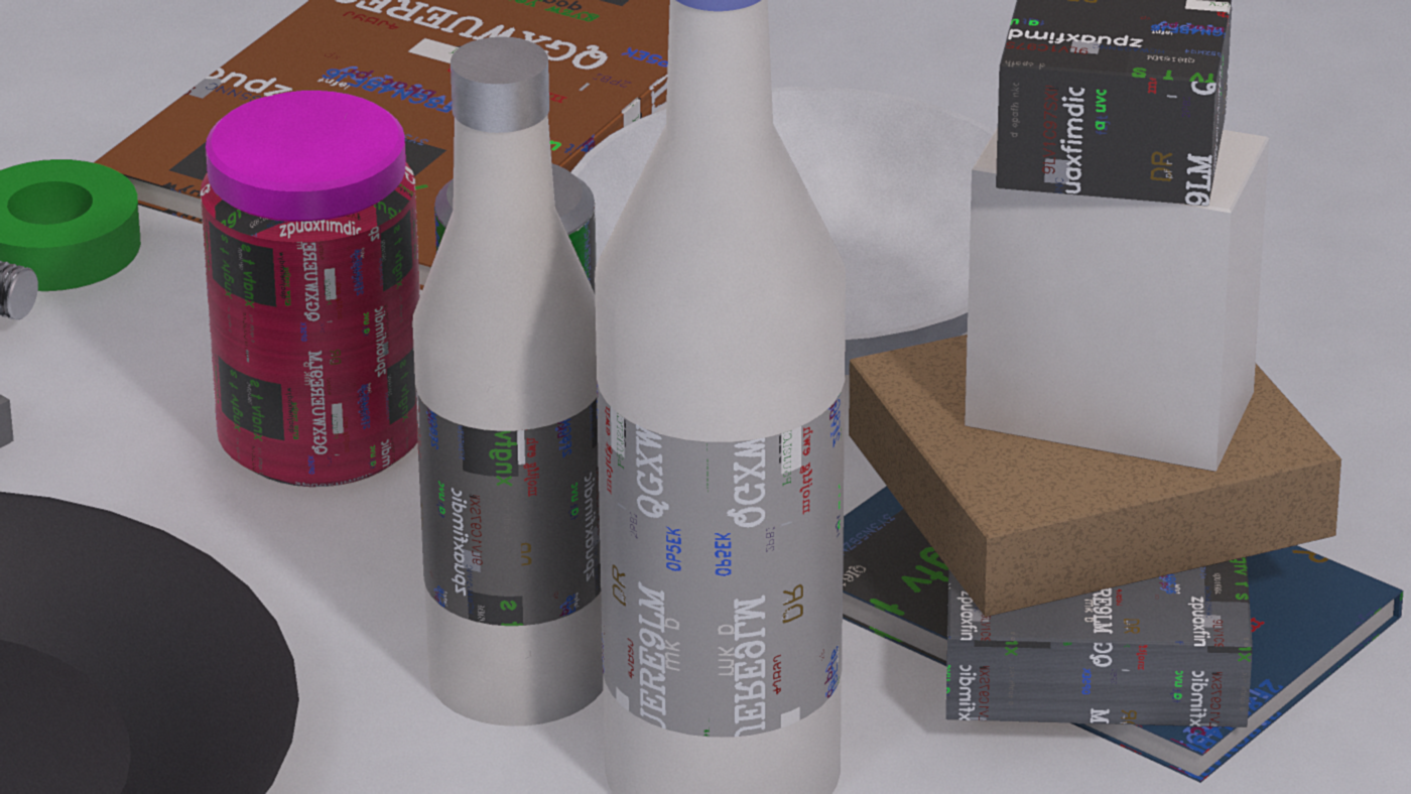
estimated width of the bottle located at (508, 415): 0.06 m
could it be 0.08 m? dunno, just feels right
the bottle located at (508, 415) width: 0.06 m
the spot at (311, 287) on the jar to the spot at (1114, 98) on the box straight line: 0.31 m
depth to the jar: 1.72 m
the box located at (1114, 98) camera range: 1.57 m
